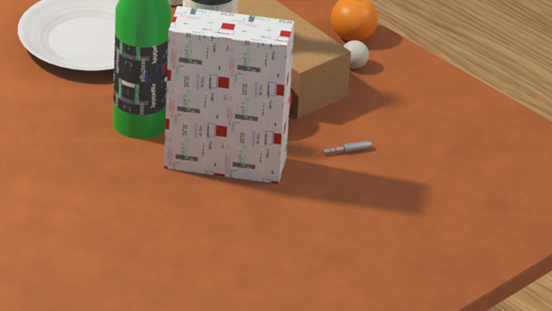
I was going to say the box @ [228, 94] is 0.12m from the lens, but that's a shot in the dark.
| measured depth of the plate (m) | 4.48 |
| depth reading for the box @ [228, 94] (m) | 4.12 |
